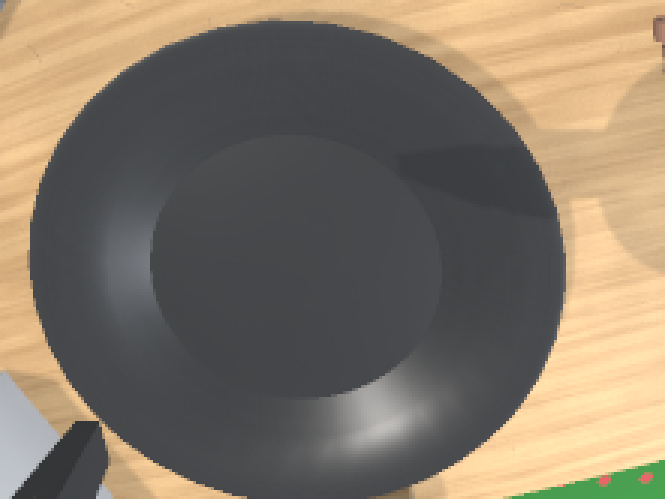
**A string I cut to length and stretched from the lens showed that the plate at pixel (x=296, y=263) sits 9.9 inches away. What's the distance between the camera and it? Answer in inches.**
9.9 inches

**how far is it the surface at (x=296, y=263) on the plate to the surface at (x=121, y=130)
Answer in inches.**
about 2.8 inches

